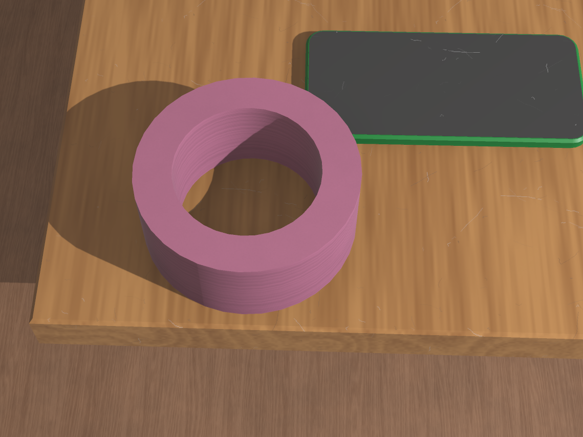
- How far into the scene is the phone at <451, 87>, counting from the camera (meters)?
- 0.598 meters, roughly.
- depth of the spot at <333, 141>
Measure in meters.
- The depth is 0.531 meters.
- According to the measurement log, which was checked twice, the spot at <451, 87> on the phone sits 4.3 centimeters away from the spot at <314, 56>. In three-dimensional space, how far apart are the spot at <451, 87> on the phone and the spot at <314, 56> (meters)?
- Based on your figure, 0.043 meters.
